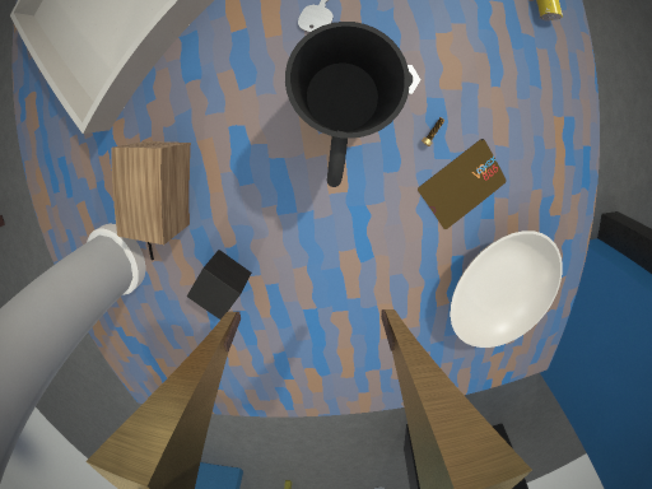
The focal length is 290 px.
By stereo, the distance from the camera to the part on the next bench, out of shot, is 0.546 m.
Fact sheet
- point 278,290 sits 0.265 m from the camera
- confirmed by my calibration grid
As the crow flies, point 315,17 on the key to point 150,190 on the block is 0.178 m.
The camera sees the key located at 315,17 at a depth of 0.169 m.
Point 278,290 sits 0.265 m from the camera.
